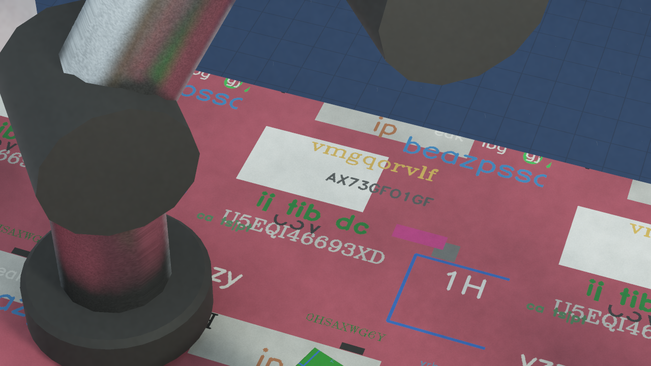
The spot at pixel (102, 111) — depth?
approx. 74.4 cm
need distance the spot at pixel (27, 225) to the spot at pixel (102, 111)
approx. 25.3 cm
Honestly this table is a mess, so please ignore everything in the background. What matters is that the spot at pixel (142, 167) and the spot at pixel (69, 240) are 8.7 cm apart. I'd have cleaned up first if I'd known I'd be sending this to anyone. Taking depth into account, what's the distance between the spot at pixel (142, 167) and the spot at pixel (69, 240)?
8.7 cm
